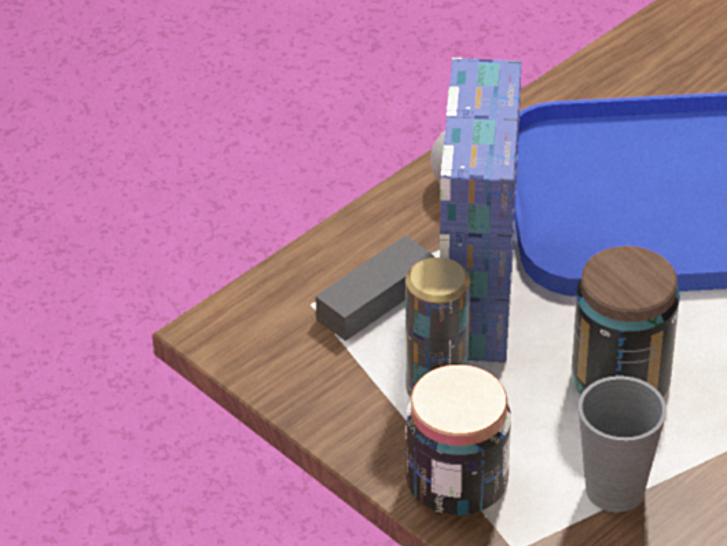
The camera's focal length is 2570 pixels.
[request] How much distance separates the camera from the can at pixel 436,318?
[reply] About 2.1 m from the camera.
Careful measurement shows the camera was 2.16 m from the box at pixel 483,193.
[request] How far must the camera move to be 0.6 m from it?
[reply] That comes to 1.56 m.
